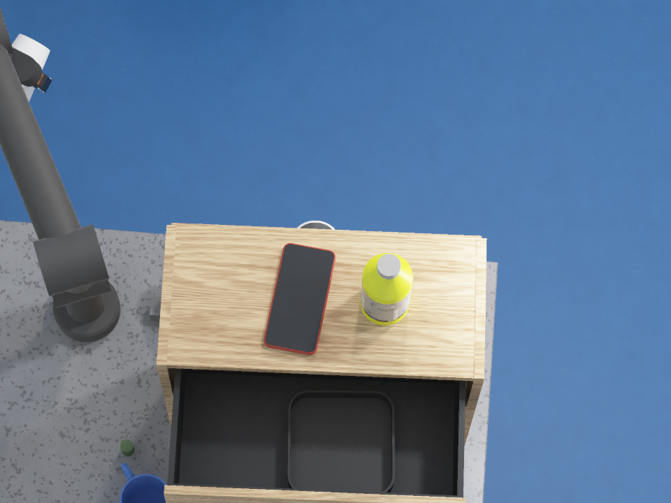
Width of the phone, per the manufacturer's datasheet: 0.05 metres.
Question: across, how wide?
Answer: 0.05 metres

